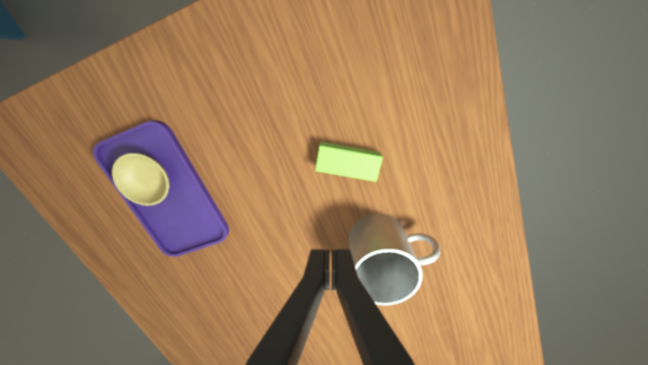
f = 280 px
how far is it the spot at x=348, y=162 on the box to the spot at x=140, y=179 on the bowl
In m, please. 0.312 m.
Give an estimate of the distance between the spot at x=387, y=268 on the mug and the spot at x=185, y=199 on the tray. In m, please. 0.335 m.
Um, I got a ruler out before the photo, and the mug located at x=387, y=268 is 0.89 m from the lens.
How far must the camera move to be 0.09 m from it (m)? 0.8 m.
